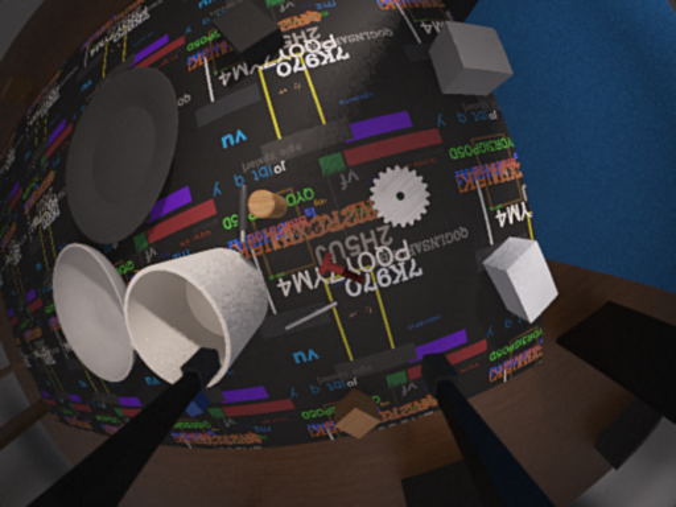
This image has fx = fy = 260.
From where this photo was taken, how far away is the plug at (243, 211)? Approximately 21.1cm
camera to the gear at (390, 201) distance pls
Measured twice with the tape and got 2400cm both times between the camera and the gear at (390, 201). About 21.1cm, going by the photo. Is 2400cm a typo?
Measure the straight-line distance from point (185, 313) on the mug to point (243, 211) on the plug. Approximately 11.4cm
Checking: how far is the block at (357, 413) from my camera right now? Approximately 21.2cm
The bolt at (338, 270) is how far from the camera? Approximately 21.2cm
